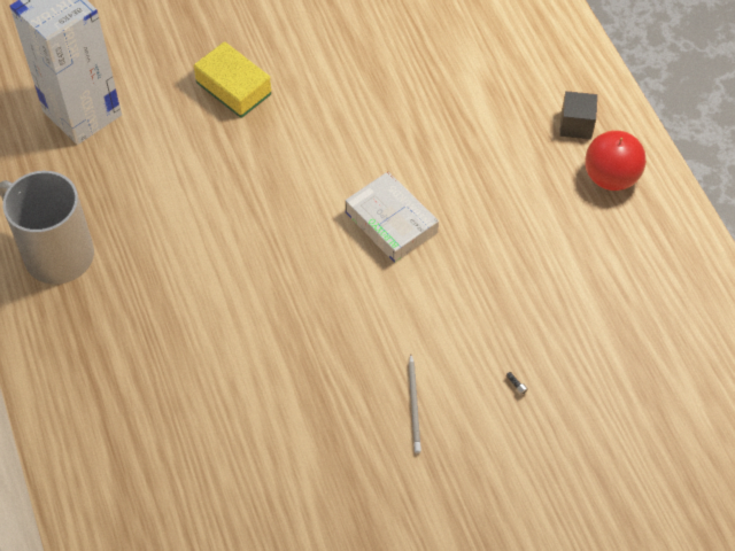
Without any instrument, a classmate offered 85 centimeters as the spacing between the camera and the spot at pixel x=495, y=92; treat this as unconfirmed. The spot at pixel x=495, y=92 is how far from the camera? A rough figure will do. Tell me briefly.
Maybe 176 centimeters.
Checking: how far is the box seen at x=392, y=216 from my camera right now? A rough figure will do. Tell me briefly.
Around 163 centimeters.
